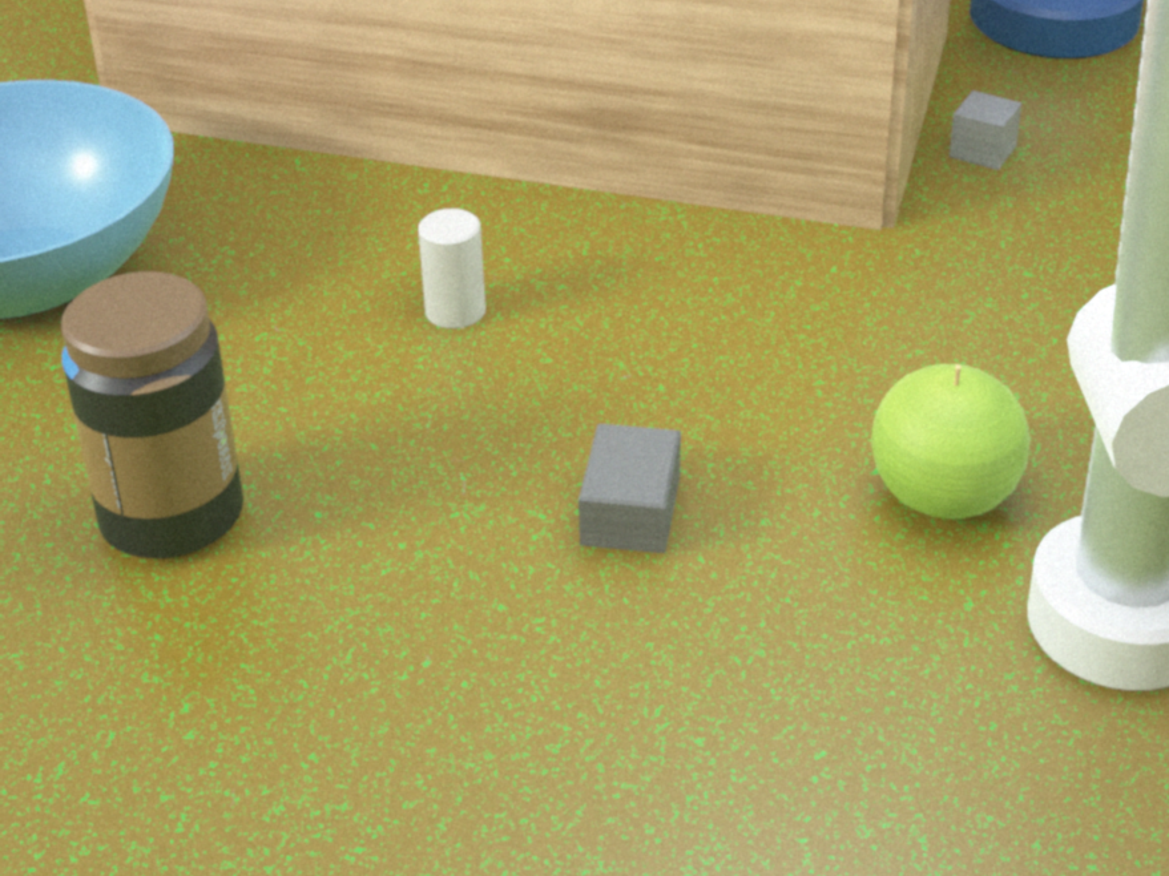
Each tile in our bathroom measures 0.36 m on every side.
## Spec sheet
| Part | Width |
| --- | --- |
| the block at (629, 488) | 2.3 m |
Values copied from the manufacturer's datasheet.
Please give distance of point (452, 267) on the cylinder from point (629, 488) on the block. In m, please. 0.183 m
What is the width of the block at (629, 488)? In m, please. 2.3 m can't be right. It looks like about 0.042 m.
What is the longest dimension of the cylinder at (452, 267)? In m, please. 0.062 m
